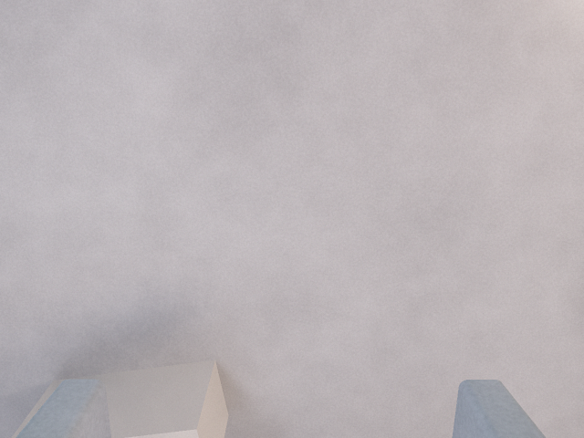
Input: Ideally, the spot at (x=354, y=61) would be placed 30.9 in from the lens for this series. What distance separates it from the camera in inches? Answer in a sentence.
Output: The camera is separated from the spot at (x=354, y=61) by 7 in.
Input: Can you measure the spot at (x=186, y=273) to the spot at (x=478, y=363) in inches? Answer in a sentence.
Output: The distance from the spot at (x=186, y=273) to the spot at (x=478, y=363) is 5 in.
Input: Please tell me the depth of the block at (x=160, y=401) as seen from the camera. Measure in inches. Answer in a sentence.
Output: The depth of the block at (x=160, y=401) is 7.7 in.
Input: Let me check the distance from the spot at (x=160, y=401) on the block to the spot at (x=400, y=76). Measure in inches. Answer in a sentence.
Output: The distance from the spot at (x=160, y=401) on the block to the spot at (x=400, y=76) is 5.8 in.
